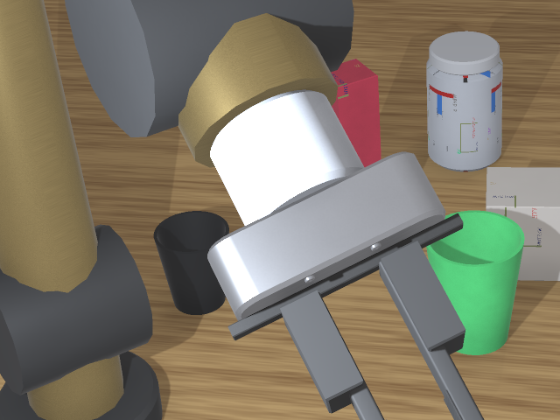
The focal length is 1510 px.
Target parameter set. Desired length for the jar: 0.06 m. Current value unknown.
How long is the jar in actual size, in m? 0.14 m
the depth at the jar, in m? 1.49 m
